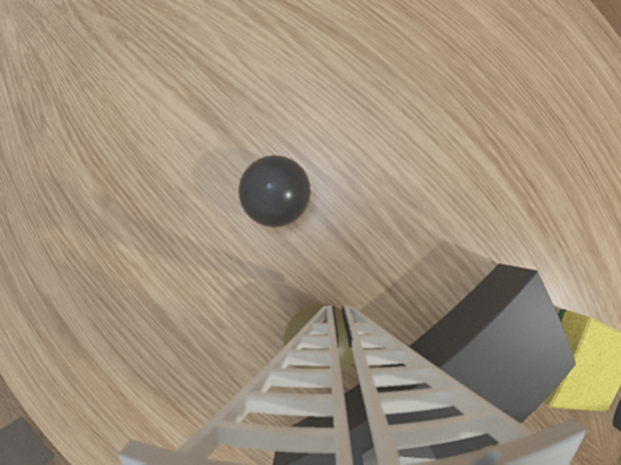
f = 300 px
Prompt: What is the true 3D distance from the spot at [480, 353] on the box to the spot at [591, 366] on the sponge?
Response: Around 13.4 centimetres.

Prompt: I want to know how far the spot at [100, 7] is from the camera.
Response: 18.1 centimetres or so.

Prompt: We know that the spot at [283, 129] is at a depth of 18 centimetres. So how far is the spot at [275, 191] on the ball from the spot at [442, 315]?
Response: Straight line: 13.6 centimetres.

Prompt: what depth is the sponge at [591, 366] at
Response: It's 14 centimetres away.

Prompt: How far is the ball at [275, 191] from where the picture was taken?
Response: Depth: 14.1 centimetres.

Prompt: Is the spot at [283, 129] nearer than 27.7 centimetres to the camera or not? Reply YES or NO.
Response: YES.

